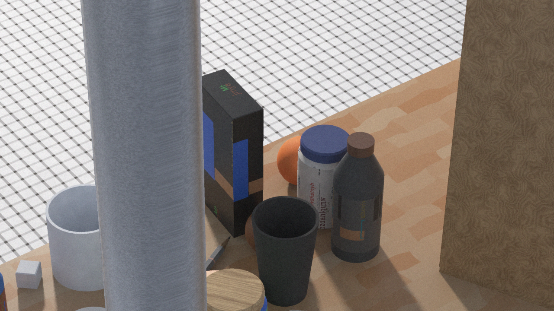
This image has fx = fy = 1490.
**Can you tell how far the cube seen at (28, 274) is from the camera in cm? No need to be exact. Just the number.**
164

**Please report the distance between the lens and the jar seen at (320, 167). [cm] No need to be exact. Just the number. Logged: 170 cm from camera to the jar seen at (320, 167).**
170

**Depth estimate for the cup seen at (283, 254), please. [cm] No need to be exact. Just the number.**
160

